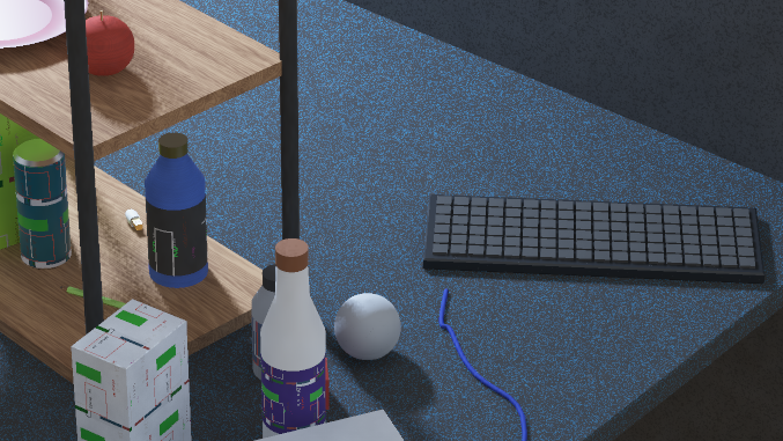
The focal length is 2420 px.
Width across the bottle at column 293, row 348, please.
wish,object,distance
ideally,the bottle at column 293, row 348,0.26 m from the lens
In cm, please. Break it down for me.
Depth ≈ 222.0 cm
Endpoints: (260, 338), (324, 337)
Apparent size = √((324 - 260)² + (338 - 337)²) = 64 px
True size = depth × apparent size / focal length = 222.0 × 64 / 2420 = 5.9 cm
